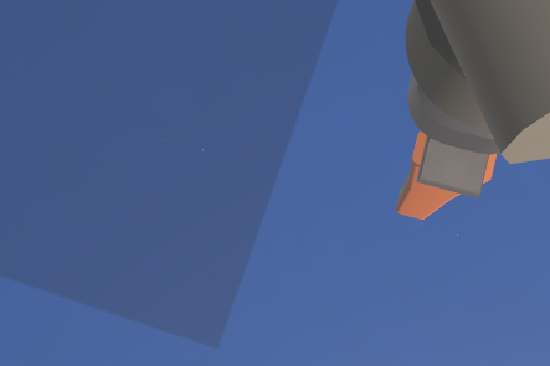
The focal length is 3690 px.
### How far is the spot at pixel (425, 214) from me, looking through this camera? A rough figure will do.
134 centimeters.

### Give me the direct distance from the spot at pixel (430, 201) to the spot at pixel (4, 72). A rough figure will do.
83 centimeters.

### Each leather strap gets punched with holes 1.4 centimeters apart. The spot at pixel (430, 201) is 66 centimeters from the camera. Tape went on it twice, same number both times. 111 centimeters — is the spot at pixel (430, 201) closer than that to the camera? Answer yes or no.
Yes.

